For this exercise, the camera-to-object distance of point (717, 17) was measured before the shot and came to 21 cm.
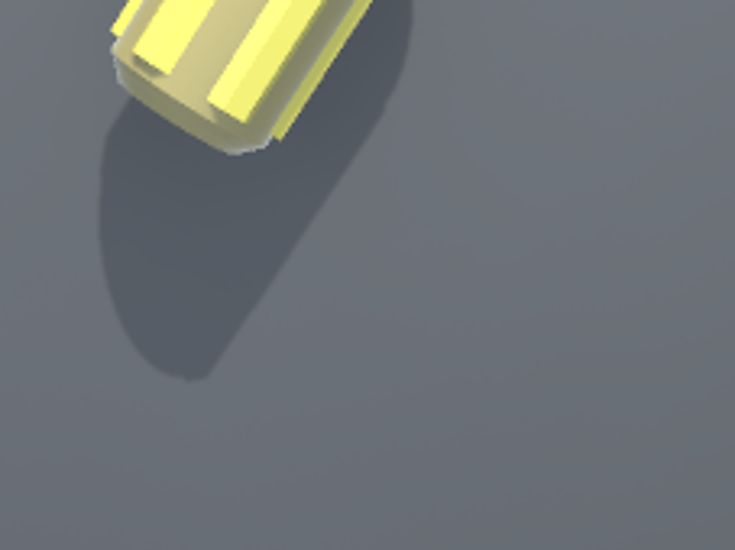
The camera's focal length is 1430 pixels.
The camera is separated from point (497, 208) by 21 cm.
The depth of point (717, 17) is 21 cm.
